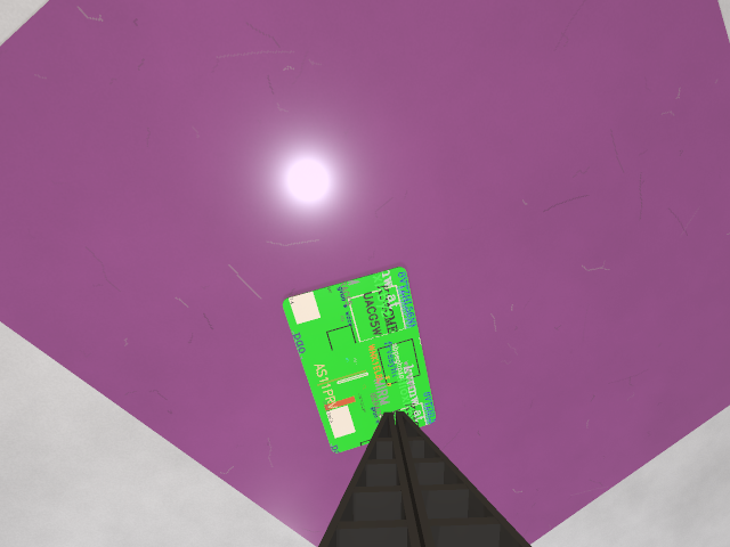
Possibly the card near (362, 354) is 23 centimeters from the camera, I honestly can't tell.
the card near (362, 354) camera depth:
17.3 centimeters
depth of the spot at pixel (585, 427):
21.3 centimeters
